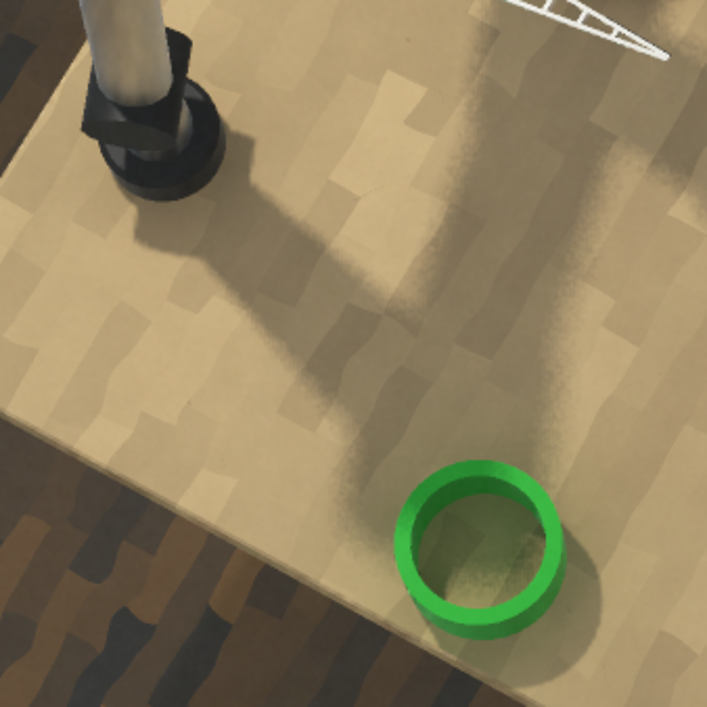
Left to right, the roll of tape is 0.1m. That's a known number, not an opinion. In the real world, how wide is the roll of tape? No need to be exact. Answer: 0.1m
